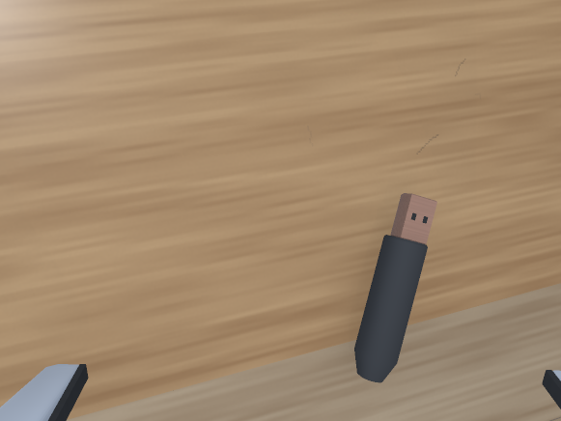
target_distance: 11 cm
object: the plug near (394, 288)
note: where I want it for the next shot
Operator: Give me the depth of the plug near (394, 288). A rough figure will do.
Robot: 12 cm, roughly.
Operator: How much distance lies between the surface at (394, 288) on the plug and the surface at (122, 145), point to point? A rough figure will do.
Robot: Straight line: 8 cm.
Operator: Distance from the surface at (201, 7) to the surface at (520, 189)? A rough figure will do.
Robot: They're about 11 cm apart.
